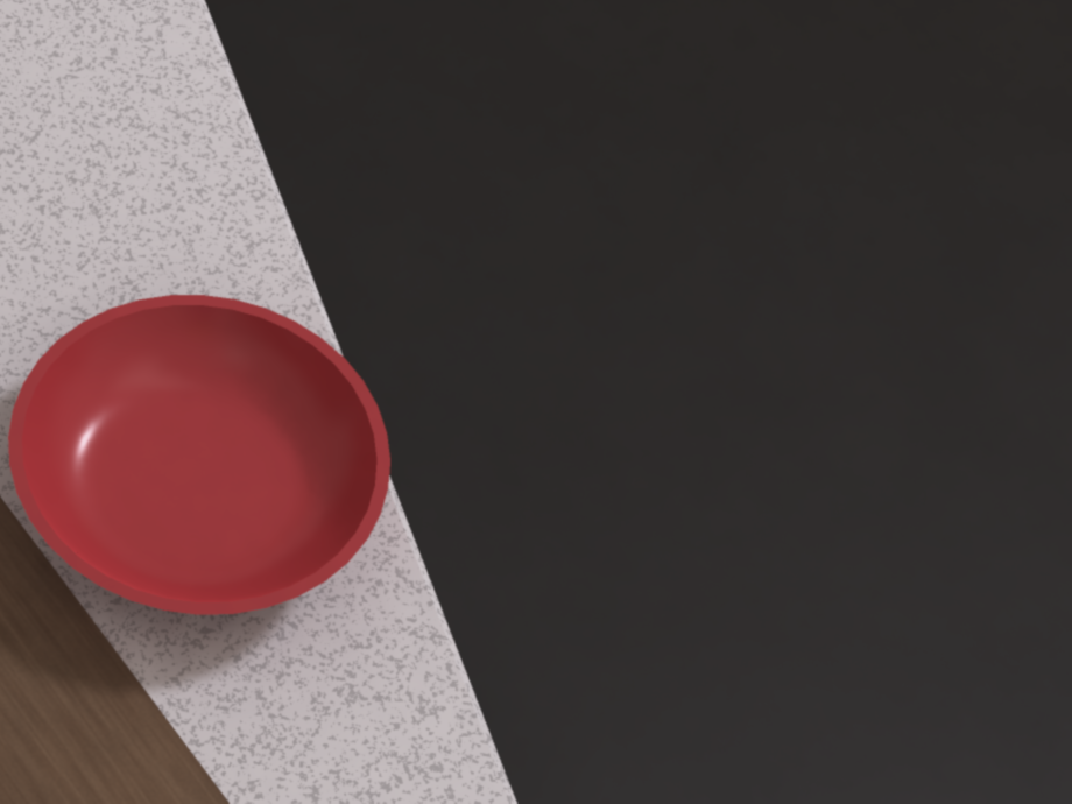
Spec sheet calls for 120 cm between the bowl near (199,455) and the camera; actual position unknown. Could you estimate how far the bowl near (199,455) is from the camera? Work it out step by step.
Real size ~ 8.4 cm
Endpoints: (9, 455), (389, 455)
Size in the image = 389 - 9 = 380 px
Focal length ~ 2940 px
Distance from the camera = focal length * real size / size in the image = 2940 * 8.4 / 380 = 65.0 cm
